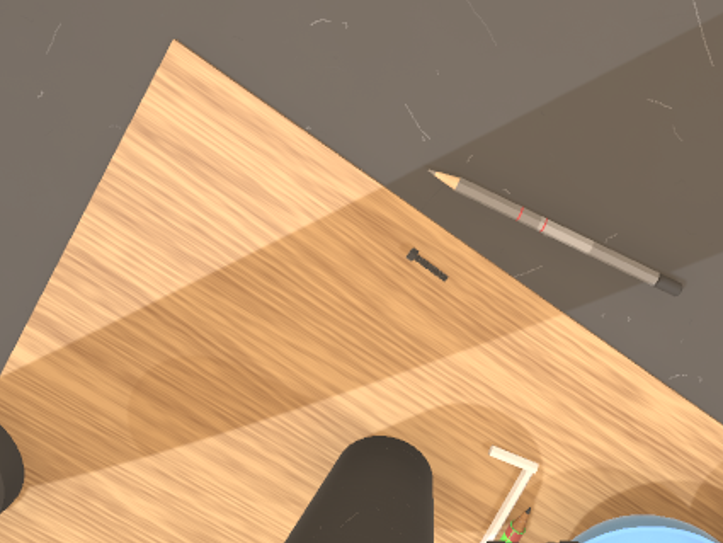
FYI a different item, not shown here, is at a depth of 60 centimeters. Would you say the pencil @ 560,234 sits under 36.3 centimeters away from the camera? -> yep
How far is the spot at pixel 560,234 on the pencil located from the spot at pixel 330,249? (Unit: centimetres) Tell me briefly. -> They're about 11.9 centimeters apart.
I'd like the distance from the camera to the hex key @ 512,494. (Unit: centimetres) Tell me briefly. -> That's 37.1 centimeters.
